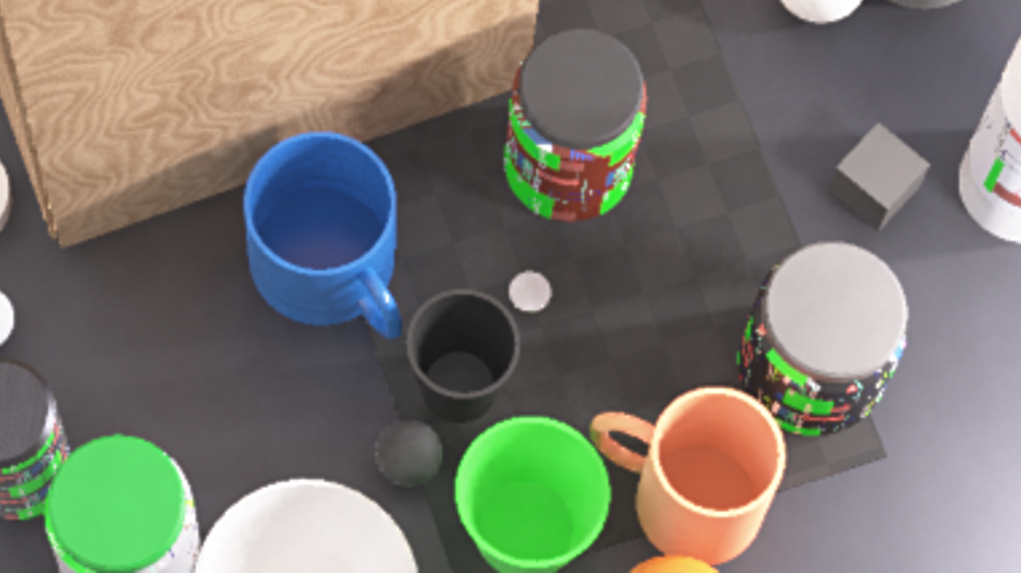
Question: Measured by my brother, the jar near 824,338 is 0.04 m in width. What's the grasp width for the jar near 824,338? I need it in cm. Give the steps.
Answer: True size = 4.0 cm (as stated)
There's nothing to calculate: the width is 4.0 cm.
